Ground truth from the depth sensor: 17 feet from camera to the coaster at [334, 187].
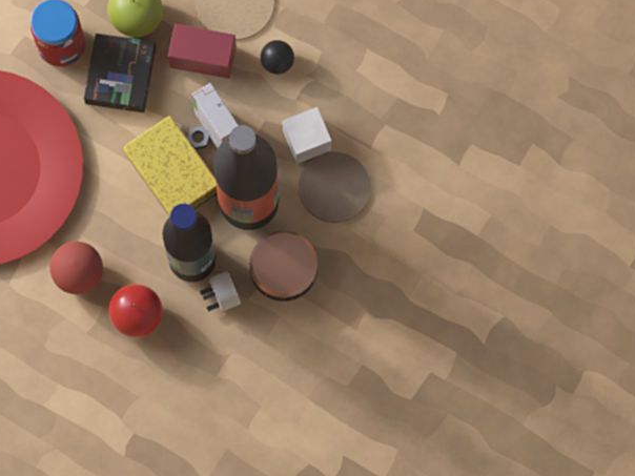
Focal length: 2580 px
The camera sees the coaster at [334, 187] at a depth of 17 feet.
